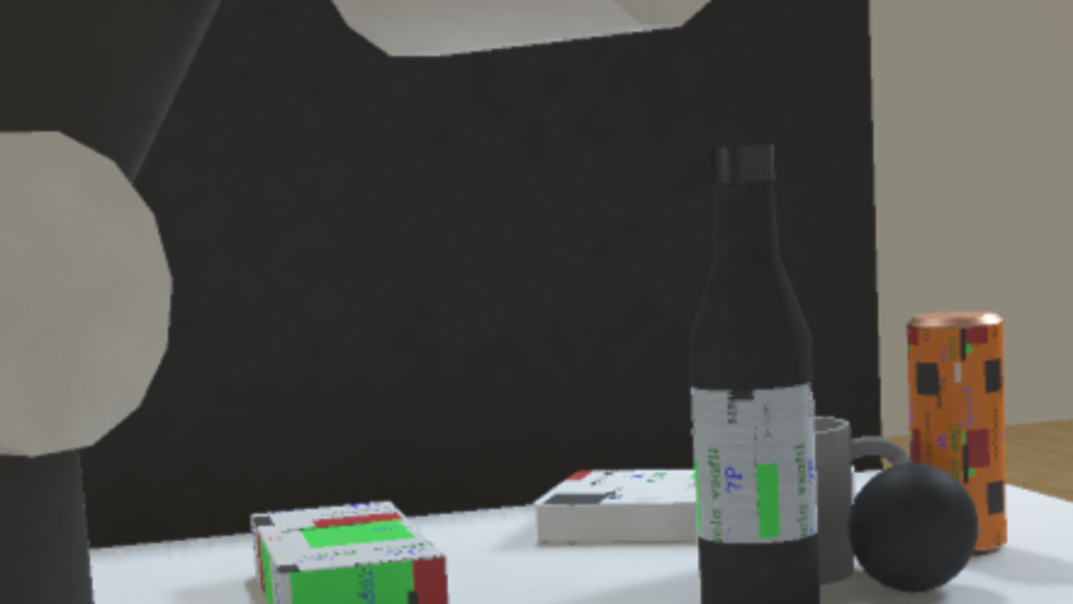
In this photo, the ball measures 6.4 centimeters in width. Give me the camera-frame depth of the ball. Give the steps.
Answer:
Real span ≈ 6.4 cm (from the question)
Edges: (847, 527), (976, 527)
Apparent span = 976 - 847 = 129 px
Focal length ≈ 1830 px
Depth = focal length · real span / apparent span = 1830 · 6.4 / 129 = 90.8 cm
